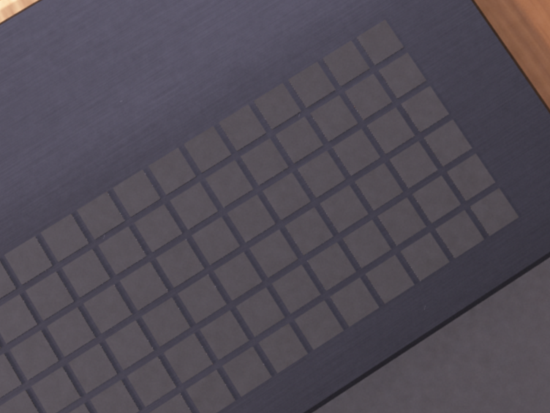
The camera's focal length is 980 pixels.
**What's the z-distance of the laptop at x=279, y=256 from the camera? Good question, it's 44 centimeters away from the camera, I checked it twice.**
44 centimeters from the camera.

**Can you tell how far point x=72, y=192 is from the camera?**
The camera is 44.8 centimeters from point x=72, y=192.

